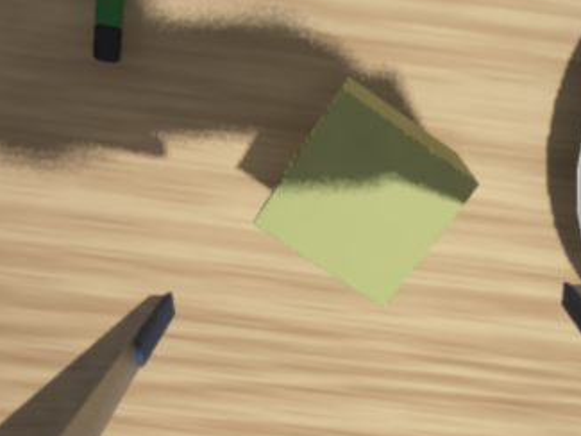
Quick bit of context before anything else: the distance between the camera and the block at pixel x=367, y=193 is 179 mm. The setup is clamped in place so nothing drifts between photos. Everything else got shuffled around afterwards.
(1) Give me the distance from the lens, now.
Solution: 179 mm.
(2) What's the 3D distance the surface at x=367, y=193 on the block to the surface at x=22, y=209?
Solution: 140 mm.
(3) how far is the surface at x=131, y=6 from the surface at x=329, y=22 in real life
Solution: 68 mm.
